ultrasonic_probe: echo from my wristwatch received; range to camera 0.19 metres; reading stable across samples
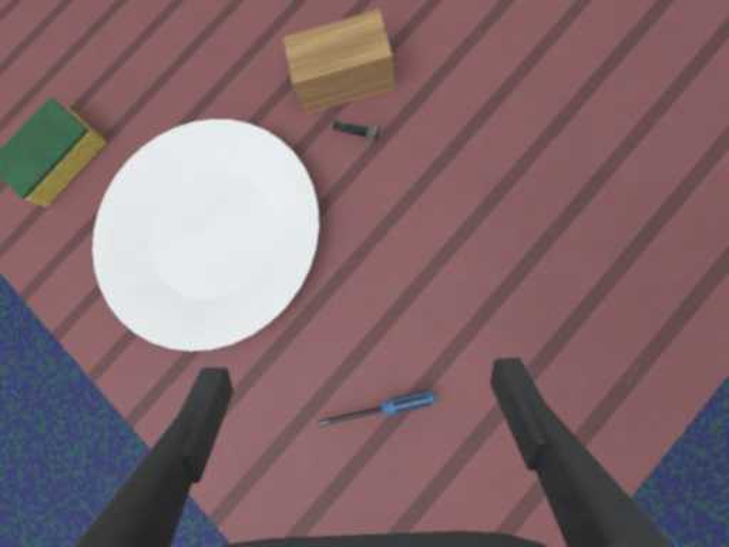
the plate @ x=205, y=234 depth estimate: 0.36 metres
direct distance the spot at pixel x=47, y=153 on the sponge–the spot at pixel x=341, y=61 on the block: 0.3 metres
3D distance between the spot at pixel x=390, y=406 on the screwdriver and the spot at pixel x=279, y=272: 0.15 metres
